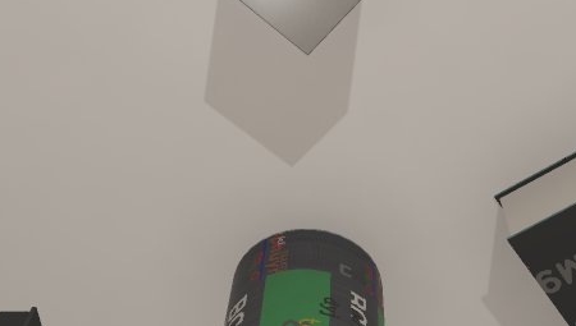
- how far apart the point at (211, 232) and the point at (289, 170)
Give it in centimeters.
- 4.7cm
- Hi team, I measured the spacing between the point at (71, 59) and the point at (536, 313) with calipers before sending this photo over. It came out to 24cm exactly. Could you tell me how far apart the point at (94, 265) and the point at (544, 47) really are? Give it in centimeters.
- 22.2cm
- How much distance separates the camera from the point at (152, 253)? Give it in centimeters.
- 37cm
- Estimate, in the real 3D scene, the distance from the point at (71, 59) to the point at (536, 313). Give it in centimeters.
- 24cm
